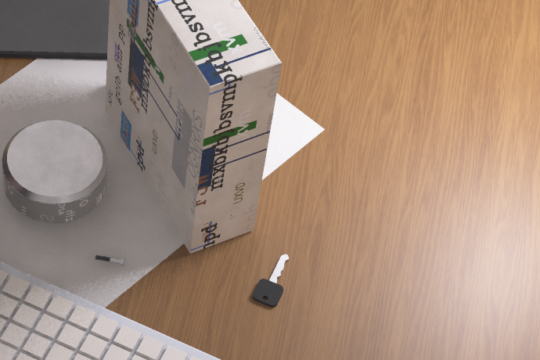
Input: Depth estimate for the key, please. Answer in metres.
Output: 1.28 metres, roughly.
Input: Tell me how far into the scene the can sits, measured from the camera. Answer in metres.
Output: 1.32 metres or so.
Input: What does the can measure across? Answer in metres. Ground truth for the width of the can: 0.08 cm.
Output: About 0.08 metres, going by the photo. Is 0.08 cm a typo?
